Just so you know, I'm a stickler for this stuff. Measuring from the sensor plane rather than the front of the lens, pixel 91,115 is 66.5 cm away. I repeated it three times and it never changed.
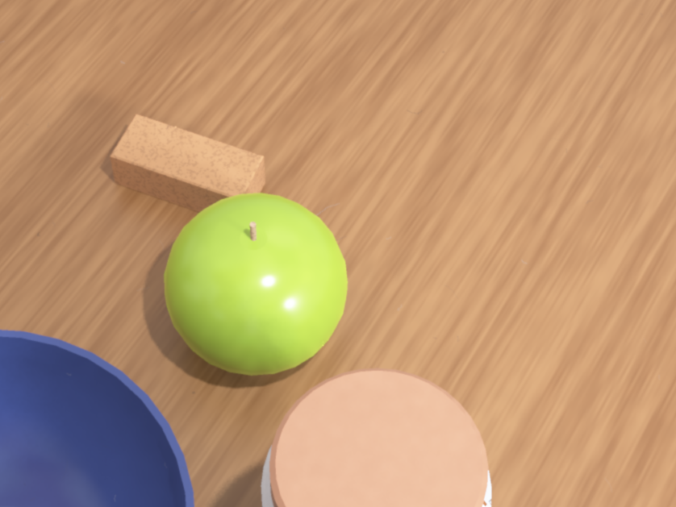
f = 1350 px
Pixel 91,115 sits 66.5 cm from the camera.
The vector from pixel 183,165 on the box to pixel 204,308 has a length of 10.3 cm.
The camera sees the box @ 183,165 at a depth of 62.2 cm.
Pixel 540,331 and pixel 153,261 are 17.9 cm apart.
